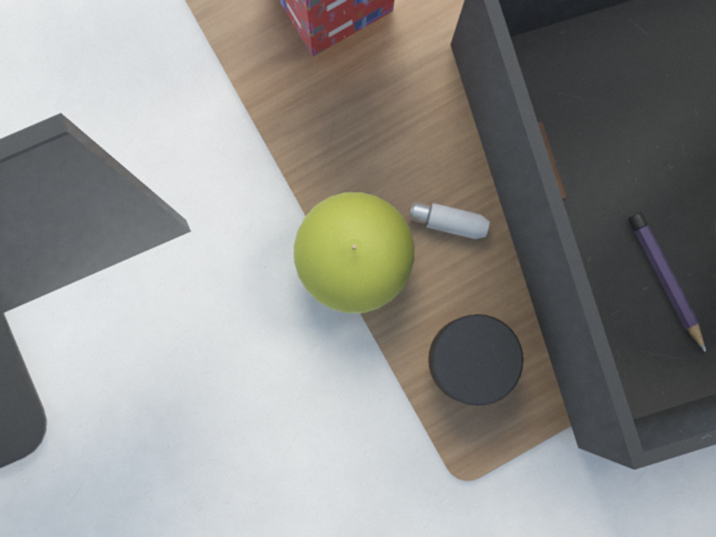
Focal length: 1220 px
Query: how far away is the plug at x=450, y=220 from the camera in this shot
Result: Roughly 85 cm.
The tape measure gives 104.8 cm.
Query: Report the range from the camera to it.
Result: It's 104.8 cm, as stated.
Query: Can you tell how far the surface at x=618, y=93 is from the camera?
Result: The camera is 107.5 cm from the surface at x=618, y=93.
